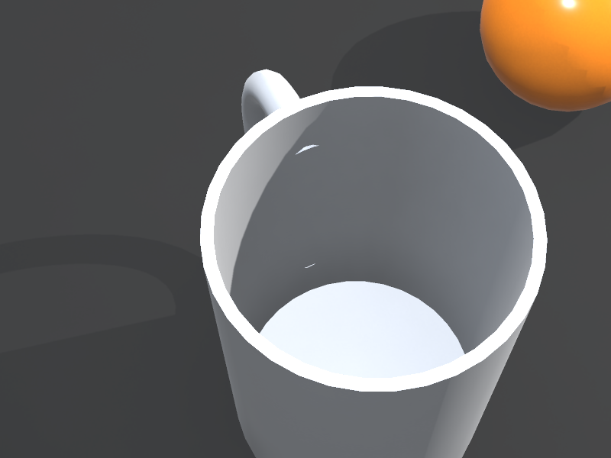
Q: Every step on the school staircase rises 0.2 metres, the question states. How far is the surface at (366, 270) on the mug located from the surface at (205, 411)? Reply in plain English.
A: The distance is about 0.069 metres.
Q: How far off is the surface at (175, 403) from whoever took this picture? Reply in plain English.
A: I'd say 0.321 metres.
